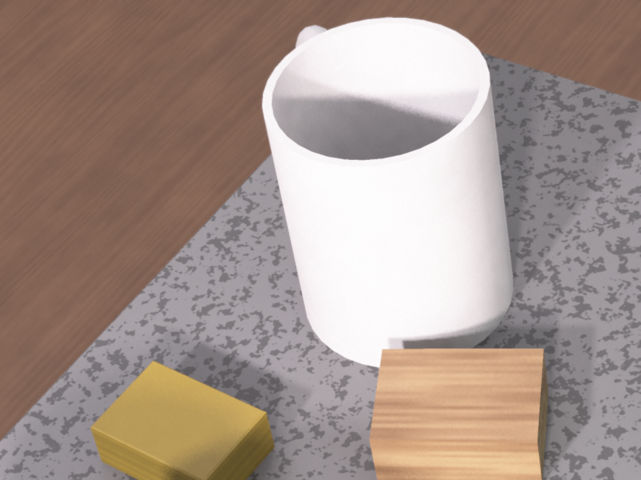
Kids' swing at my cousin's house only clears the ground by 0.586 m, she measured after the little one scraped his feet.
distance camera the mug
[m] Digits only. 0.658
